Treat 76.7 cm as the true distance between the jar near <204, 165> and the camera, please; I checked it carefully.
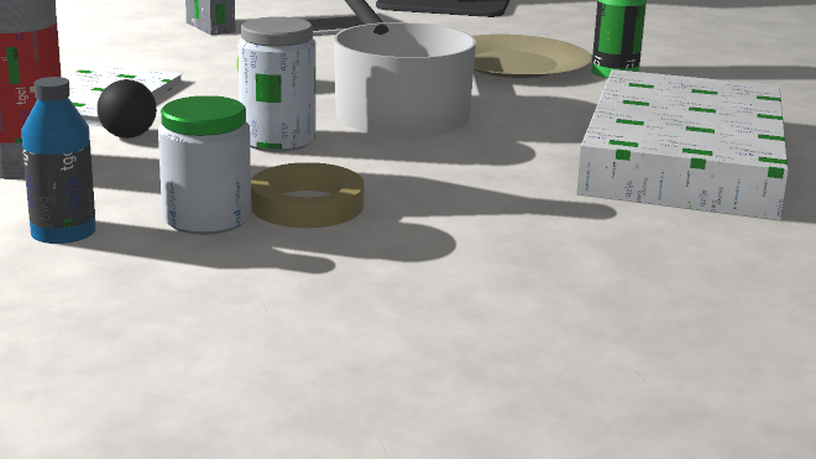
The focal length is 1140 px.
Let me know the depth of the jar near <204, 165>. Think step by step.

Depth ≈ 76.7 cm, as given
Answer: 76.7 cm
